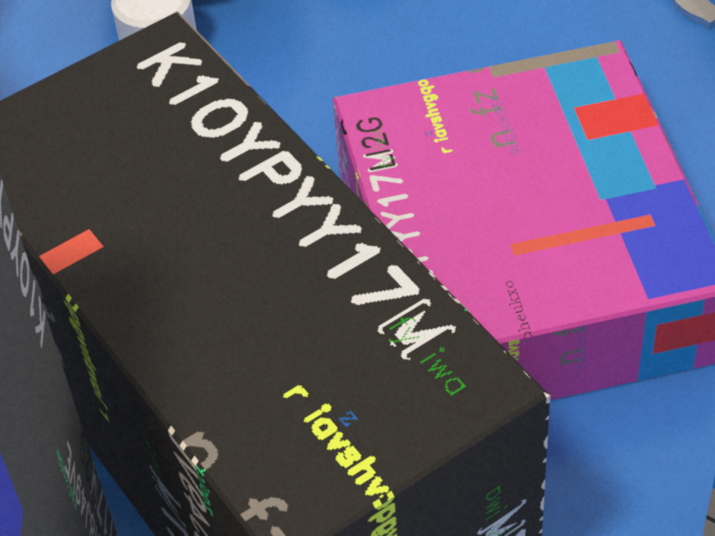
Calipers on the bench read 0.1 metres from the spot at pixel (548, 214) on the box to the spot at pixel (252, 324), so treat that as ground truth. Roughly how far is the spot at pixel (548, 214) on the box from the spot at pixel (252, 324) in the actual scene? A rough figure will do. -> According to the information above, 0.1 metres.
